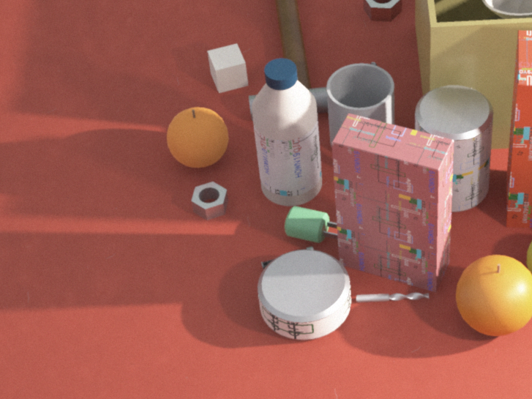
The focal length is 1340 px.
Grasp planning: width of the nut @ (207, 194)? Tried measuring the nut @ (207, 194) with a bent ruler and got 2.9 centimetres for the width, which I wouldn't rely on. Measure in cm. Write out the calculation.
Distance from the camera ≈ 132.2 cm
Edge pixels: (192, 206), (226, 195)
Apparent size = √((226 − 192)² + (206 − 195)²) = 36 px
Actual size = distance from the camera × apparent size ÷ focal length = 132.2 × 36 ÷ 1340 = 3.6 cm
